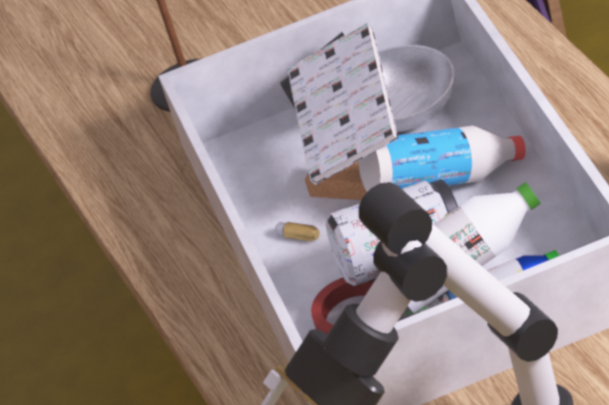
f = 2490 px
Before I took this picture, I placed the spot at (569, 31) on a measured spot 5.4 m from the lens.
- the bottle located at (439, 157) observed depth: 3.7 m
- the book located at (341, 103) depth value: 3.8 m
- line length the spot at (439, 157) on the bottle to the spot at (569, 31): 1.7 m
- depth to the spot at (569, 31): 5.4 m
